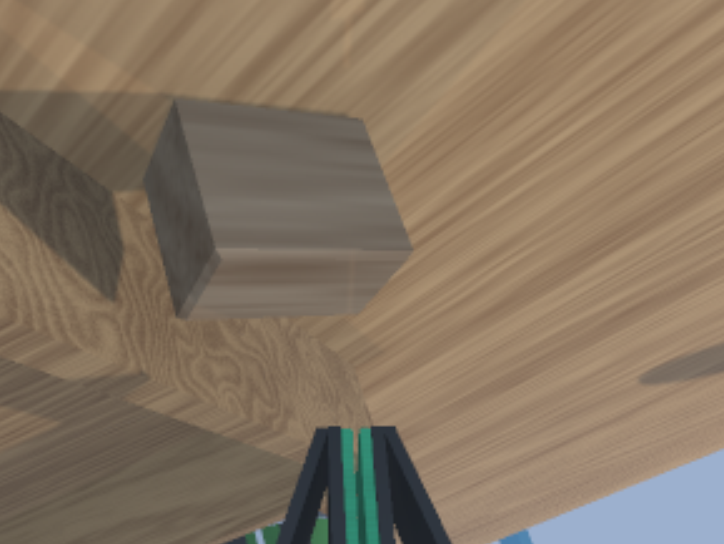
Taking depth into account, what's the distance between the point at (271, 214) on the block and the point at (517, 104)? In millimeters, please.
Approximately 52 millimetres.
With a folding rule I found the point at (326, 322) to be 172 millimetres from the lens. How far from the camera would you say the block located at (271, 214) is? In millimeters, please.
Approximately 97 millimetres.
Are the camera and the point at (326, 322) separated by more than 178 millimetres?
No.
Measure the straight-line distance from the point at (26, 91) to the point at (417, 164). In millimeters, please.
Approximately 61 millimetres.
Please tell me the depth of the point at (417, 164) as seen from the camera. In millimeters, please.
Approximately 131 millimetres.
